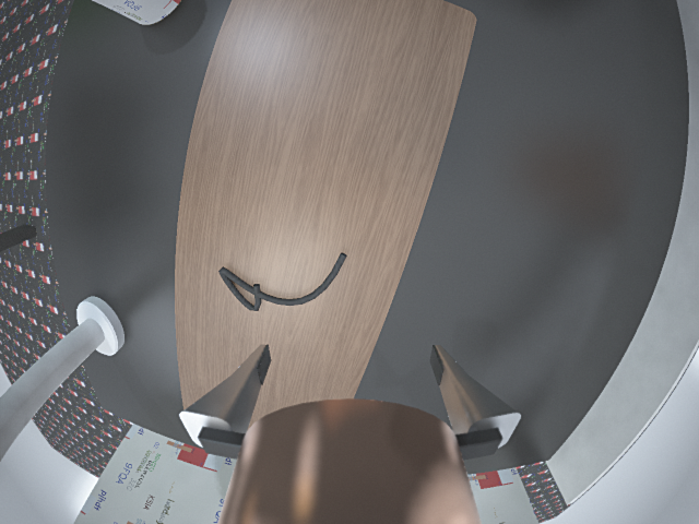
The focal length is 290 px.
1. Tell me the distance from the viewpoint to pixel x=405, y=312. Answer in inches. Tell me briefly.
Somewhere near 11.9 inches.
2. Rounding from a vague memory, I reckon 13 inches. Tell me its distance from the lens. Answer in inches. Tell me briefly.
Approximately 11.9 inches.
